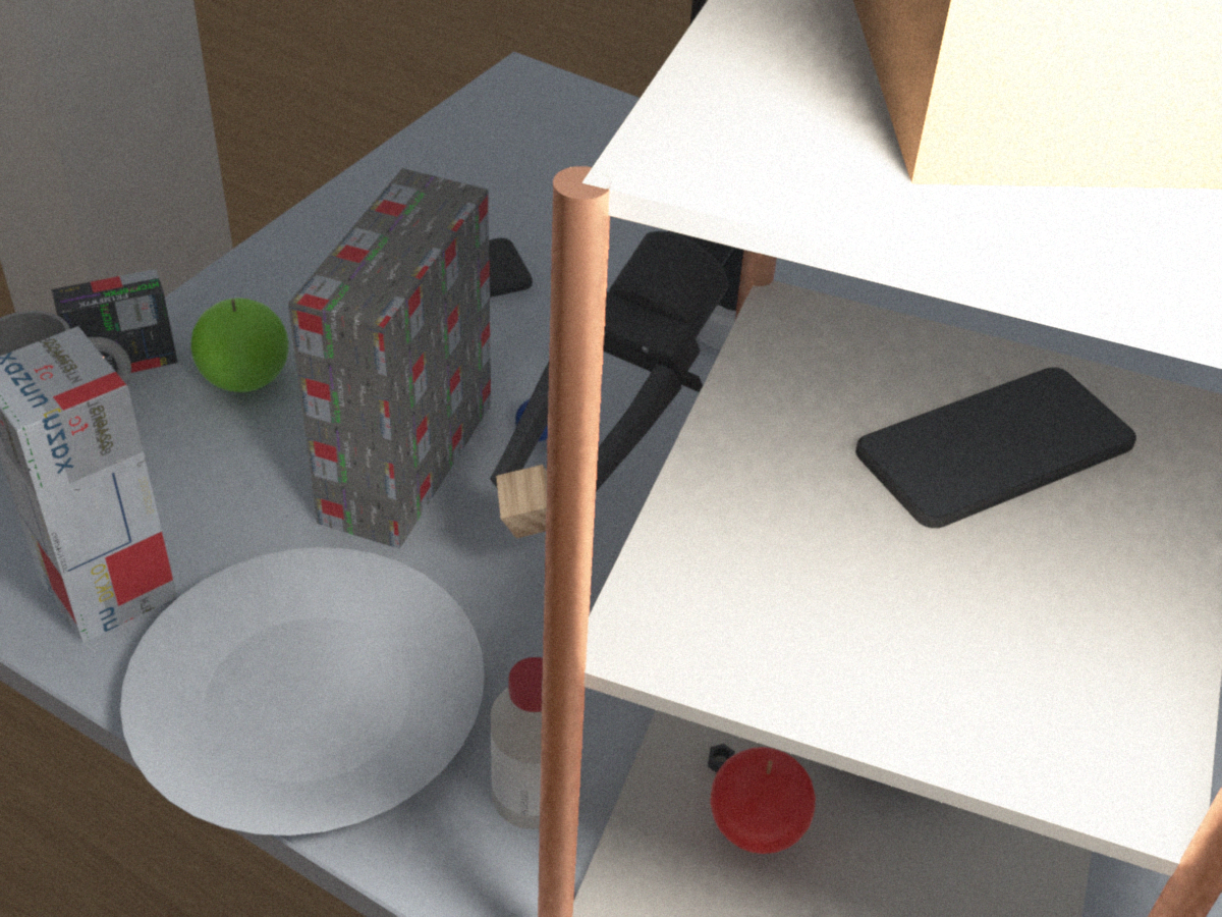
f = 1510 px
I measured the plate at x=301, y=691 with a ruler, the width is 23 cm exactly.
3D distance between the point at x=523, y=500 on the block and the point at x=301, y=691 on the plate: 20 cm
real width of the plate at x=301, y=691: 23 cm
